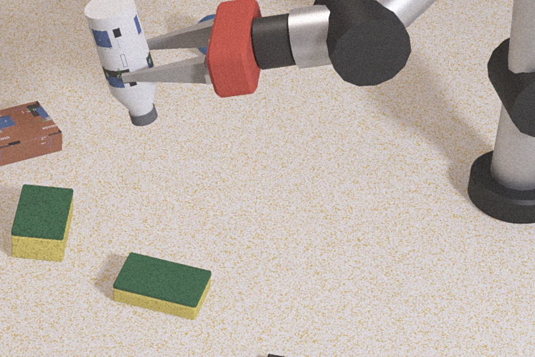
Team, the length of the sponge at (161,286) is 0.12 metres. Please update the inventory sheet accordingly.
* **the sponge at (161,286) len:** 0.12 metres
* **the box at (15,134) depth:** 2.86 metres
